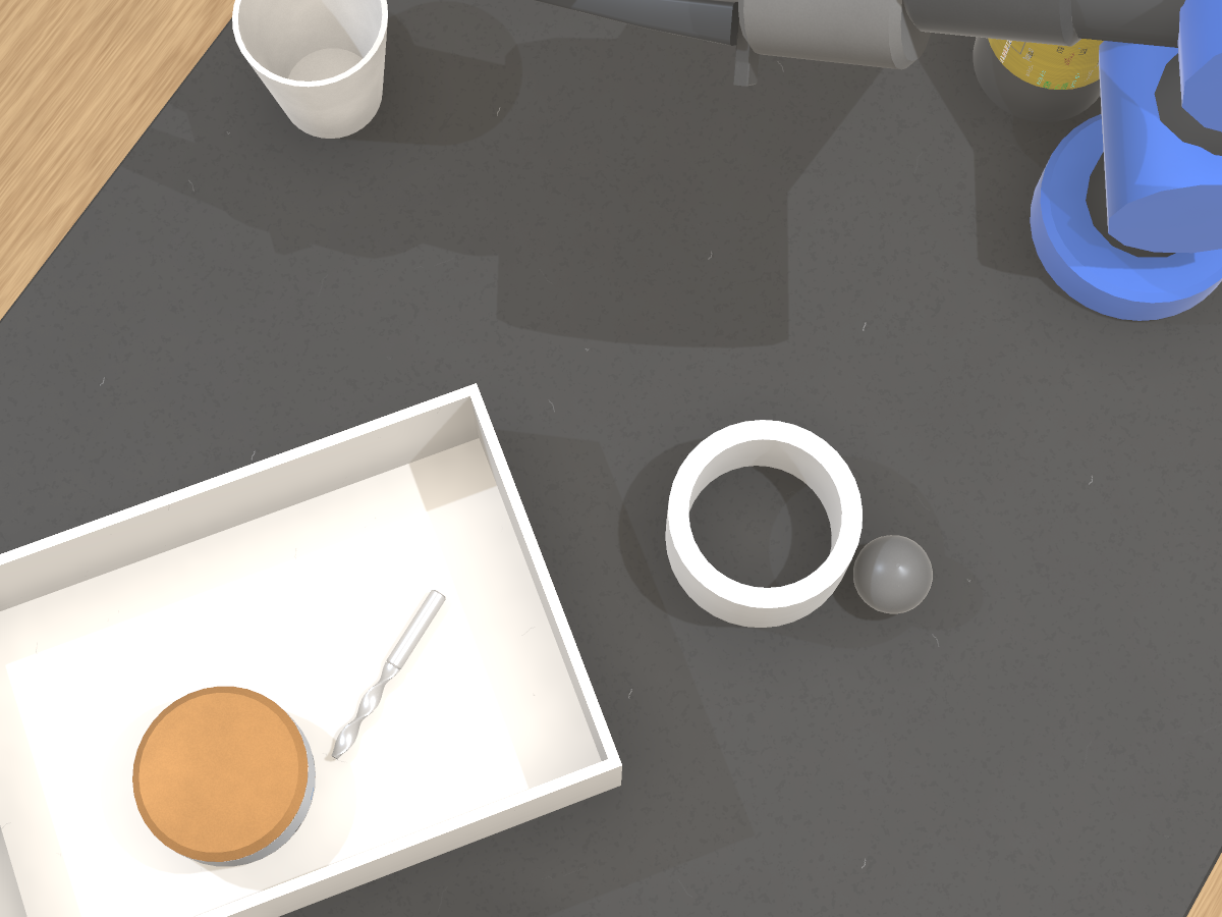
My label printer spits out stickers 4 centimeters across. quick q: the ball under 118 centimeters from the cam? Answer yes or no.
Yes
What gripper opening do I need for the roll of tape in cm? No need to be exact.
9 centimeters
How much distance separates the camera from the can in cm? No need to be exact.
99 centimeters
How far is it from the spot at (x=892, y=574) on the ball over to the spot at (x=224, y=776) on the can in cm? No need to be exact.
34 centimeters
